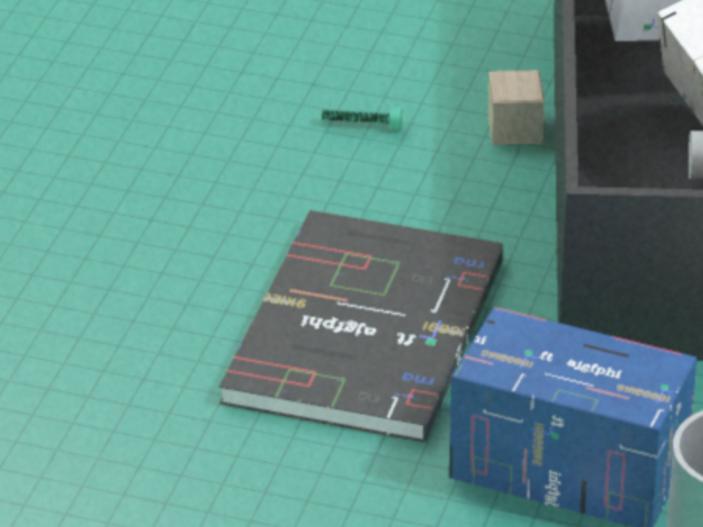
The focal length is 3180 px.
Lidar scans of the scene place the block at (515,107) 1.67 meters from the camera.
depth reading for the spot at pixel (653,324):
1.53 meters
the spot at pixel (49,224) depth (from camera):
1.63 meters
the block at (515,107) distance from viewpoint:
1.67 meters
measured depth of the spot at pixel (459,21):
1.78 meters
